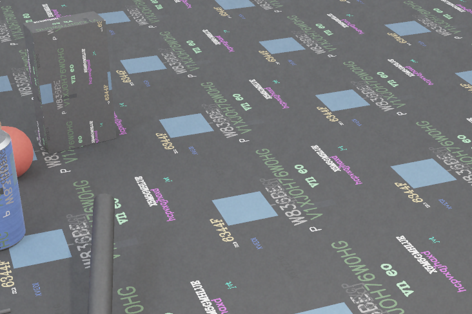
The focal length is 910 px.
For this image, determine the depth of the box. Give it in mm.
1135 mm

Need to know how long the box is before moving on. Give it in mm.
169 mm

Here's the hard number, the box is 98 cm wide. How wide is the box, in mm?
That 98 cm doesn't fit this picture. I'd estimate 98 mm.

